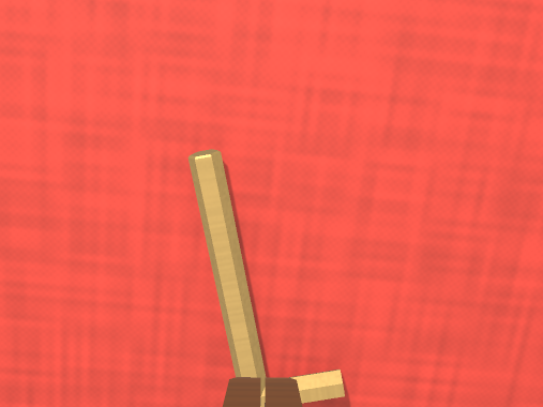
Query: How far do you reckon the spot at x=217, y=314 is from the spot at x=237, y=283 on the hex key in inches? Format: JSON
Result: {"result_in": 0.5}
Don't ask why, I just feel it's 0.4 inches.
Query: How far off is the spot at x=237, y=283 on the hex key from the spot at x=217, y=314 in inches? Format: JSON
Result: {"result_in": 0.5}
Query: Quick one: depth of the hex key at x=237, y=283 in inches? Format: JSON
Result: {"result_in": 5.5}
